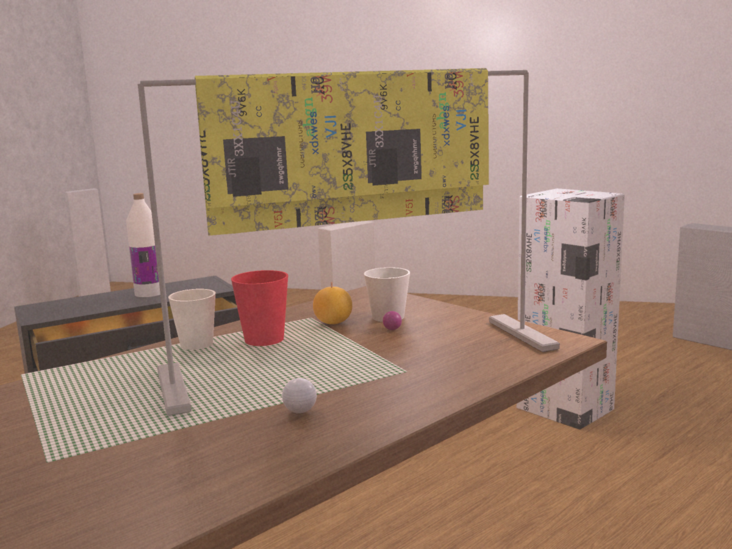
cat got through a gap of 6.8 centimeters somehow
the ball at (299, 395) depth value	87.4 centimeters
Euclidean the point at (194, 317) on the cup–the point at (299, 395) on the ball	31.7 centimeters
